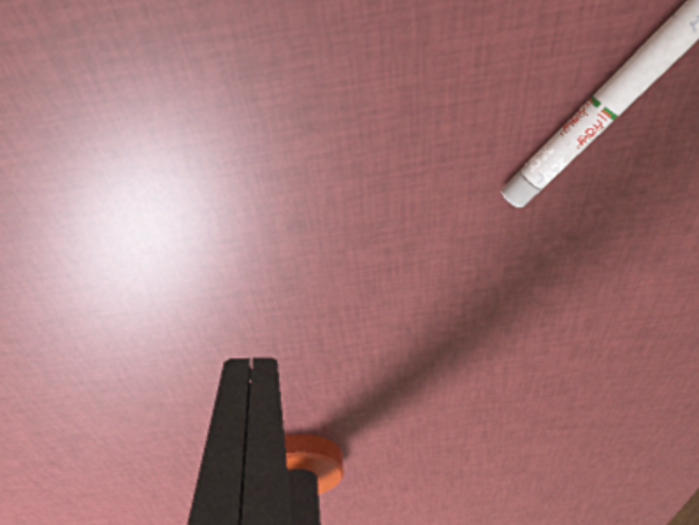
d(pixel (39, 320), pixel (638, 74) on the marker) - 363 mm.
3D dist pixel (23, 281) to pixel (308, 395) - 222 mm.
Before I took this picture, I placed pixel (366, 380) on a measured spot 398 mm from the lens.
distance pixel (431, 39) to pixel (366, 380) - 260 mm.
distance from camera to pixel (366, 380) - 398 mm.
